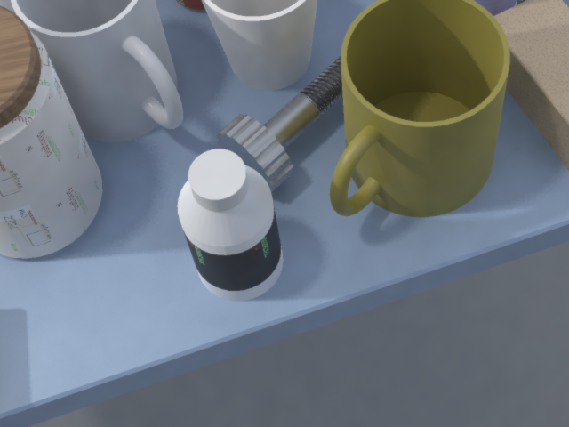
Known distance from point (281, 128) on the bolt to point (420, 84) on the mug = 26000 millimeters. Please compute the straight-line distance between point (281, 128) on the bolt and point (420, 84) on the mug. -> Roughly 97 millimeters. The 26000 millimeters figure must have the wrong number or unit.
